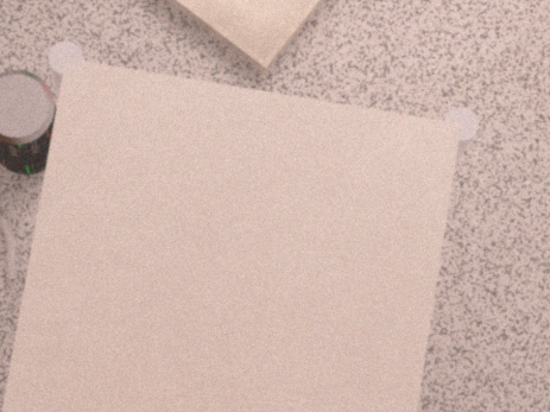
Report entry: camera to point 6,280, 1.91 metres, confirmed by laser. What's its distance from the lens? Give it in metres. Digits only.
1.91

